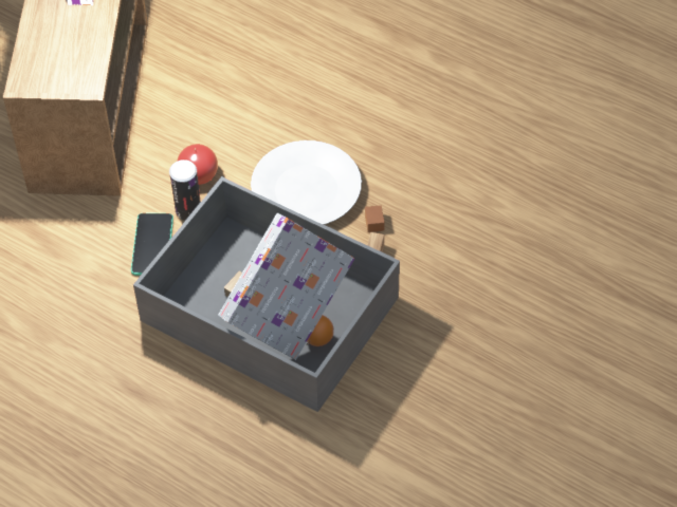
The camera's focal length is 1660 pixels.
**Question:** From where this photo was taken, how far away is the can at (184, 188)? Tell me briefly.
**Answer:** Around 10.6ft.

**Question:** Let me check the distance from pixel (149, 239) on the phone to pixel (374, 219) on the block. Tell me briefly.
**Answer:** It's about 1.5ft.

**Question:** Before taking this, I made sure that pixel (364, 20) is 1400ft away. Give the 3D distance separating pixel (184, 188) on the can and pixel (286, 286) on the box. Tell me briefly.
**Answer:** Roughly 1.1ft.

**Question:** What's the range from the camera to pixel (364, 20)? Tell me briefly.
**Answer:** About 11.9ft, going by the photo. Is 1400ft a typo?

